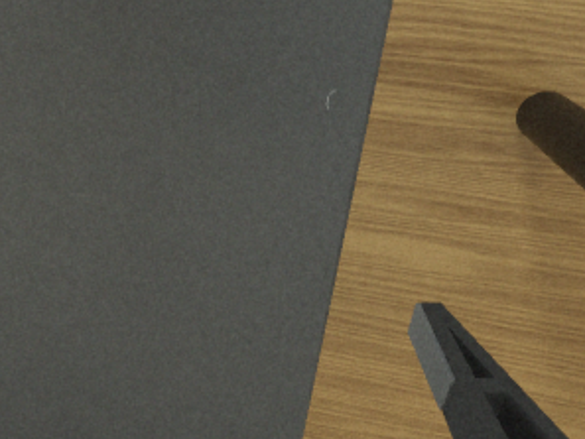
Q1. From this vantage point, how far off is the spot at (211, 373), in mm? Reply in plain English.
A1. Close to 333 mm.

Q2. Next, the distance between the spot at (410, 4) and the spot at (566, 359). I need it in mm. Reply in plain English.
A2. About 785 mm.

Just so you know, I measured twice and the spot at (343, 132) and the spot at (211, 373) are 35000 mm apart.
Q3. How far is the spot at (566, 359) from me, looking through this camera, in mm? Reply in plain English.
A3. Estimated at 1362 mm.

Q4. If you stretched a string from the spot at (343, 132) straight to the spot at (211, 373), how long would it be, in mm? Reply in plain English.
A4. I think there's been a mix-up: it looks like 152 mm, not 35000 mm.

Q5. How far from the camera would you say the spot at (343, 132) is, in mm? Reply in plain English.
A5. The spot at (343, 132) sits about 271 mm away.

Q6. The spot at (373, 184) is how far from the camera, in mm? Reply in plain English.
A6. Depth: 1197 mm.

